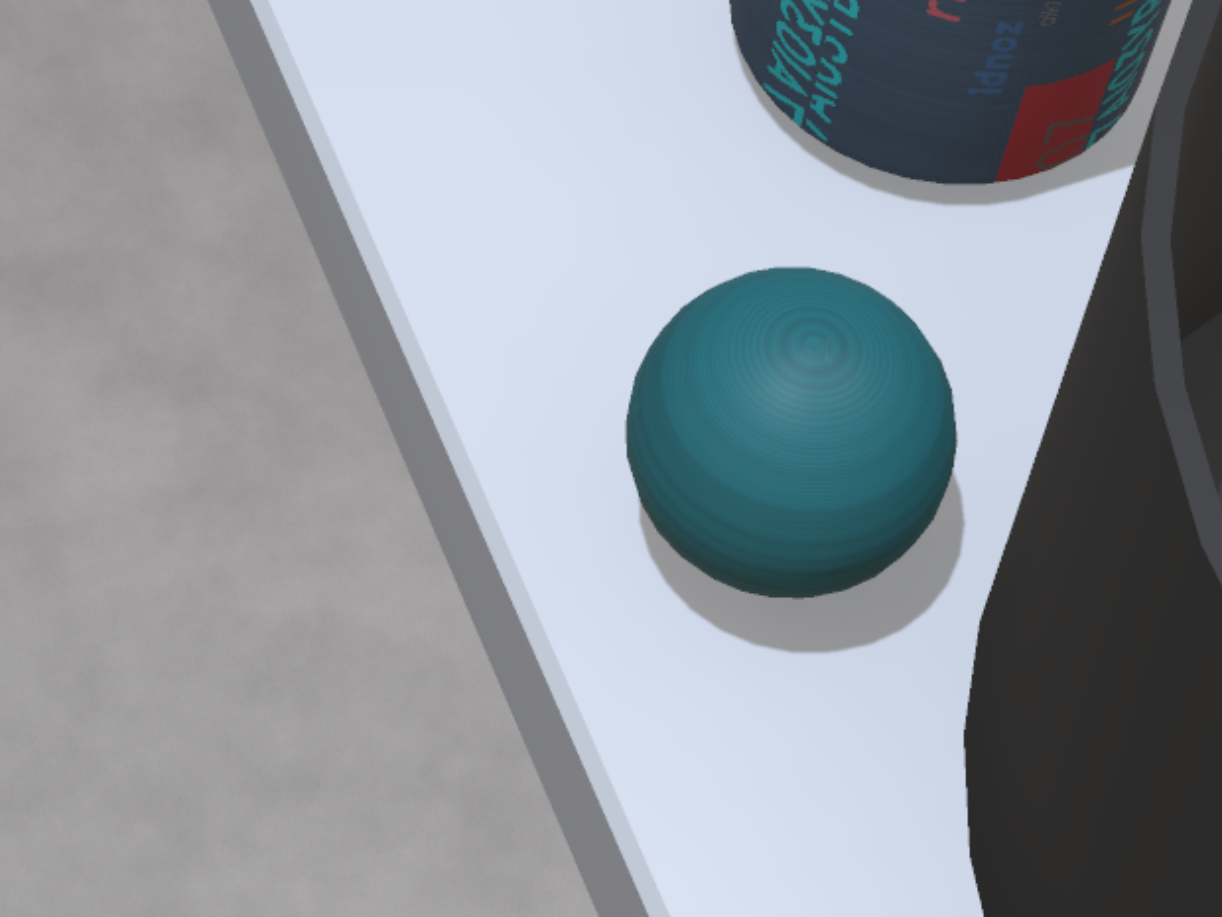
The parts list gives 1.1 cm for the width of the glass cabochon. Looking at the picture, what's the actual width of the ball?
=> 4.2 cm.
